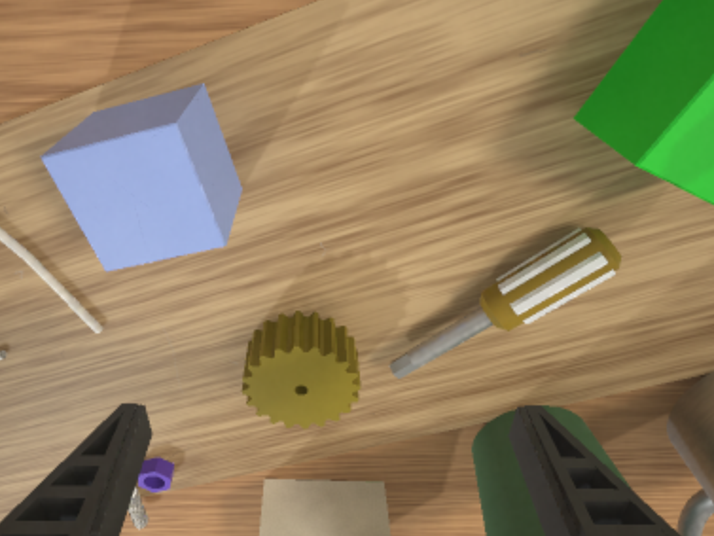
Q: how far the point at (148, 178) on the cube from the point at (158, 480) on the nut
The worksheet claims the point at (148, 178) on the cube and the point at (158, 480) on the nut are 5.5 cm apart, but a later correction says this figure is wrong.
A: 19.7 cm
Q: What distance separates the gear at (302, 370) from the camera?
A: 20.2 cm
